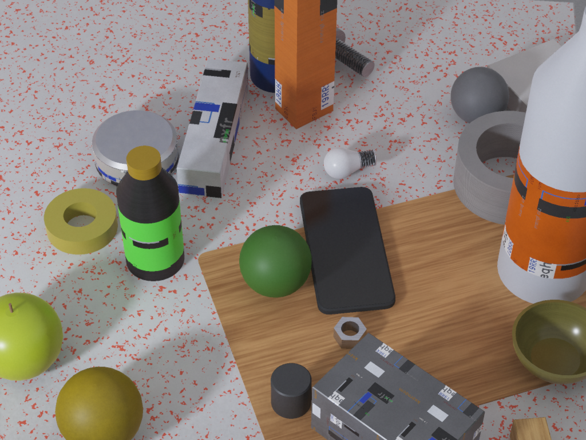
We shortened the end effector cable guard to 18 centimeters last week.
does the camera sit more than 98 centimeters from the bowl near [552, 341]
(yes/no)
yes

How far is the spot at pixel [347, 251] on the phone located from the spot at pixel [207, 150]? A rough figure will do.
~18 centimeters

